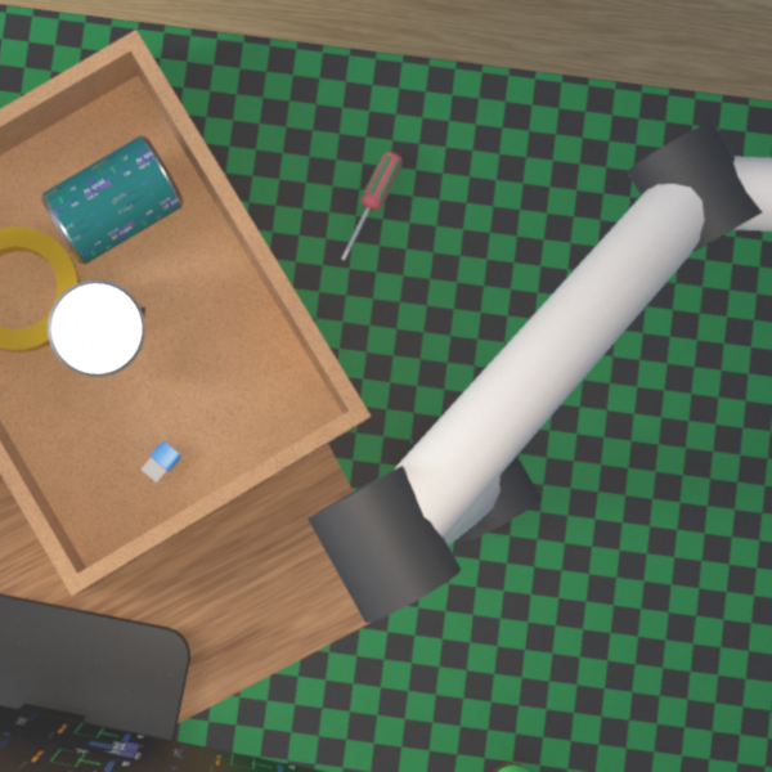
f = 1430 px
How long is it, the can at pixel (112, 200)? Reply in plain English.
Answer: The span of the can at pixel (112, 200) along its longest direction is 0.11 metres.
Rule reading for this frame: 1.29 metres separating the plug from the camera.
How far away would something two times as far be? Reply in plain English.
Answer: That comes to 2.58 metres.
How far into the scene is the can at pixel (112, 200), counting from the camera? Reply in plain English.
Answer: The z-distance from the camera to the can at pixel (112, 200) is 1.25 metres.
